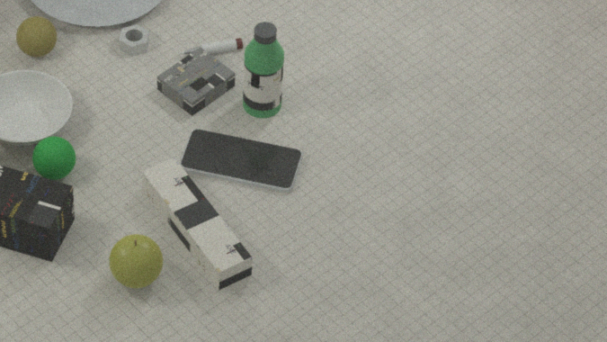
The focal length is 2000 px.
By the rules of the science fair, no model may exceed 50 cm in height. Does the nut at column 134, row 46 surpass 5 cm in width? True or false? False
